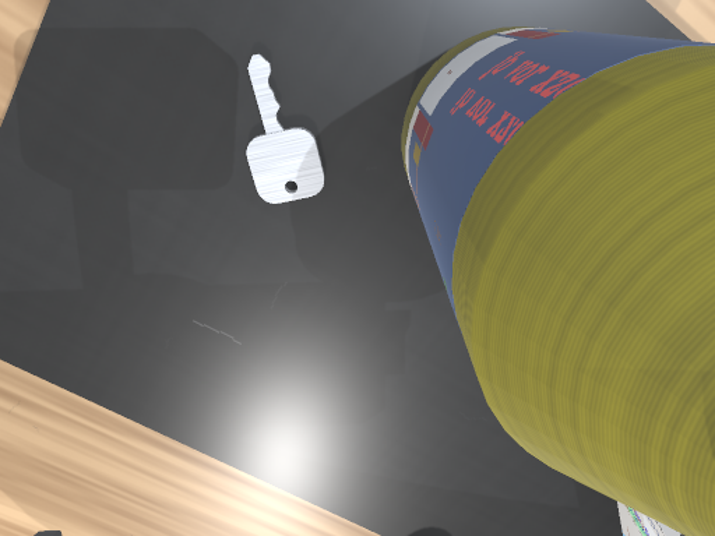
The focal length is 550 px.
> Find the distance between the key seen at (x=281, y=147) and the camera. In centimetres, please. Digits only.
16.5
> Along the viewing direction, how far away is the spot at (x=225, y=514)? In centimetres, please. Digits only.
23.7
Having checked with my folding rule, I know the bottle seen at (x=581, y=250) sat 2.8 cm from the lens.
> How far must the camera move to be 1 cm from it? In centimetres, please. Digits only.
1.8
